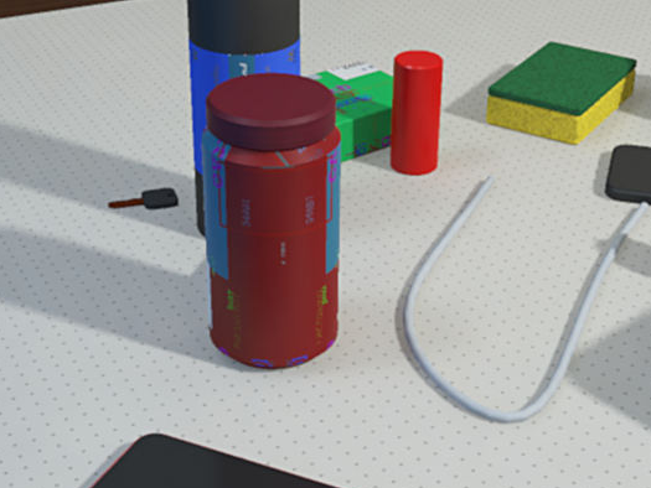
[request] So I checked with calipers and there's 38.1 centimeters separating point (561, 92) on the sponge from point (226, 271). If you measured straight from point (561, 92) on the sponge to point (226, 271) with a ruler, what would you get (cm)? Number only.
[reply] 38.1
